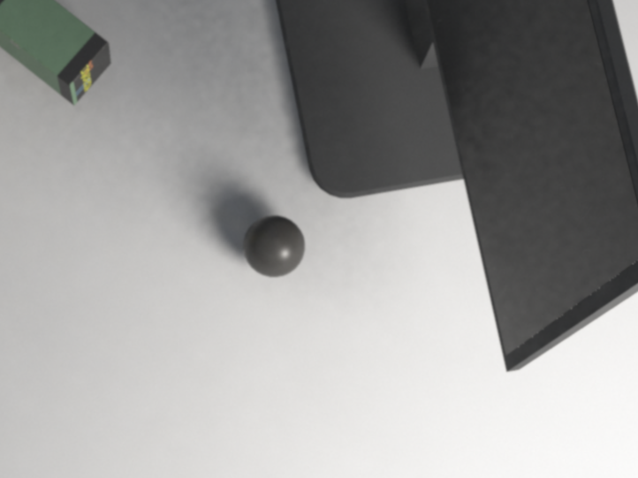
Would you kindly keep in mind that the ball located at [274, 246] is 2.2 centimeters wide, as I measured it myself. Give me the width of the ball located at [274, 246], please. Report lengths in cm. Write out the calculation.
Actual size = 2.2 cm, as given
No estimate is needed, so the answer is 2.2 cm.
